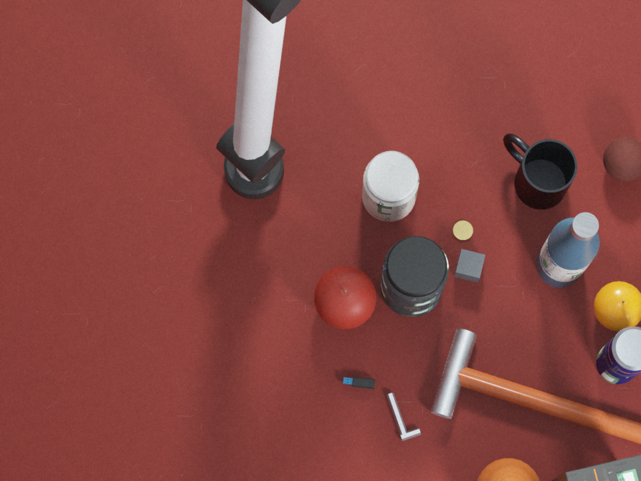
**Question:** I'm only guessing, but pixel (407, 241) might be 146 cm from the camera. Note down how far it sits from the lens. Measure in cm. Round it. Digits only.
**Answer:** 208

